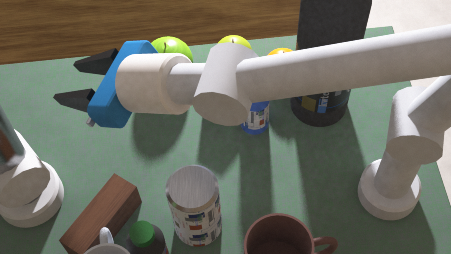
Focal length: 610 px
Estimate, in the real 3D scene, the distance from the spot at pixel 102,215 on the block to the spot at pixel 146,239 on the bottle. 103 mm
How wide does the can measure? 64 mm
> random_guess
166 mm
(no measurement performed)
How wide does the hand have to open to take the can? 64 mm
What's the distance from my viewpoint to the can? 739 mm
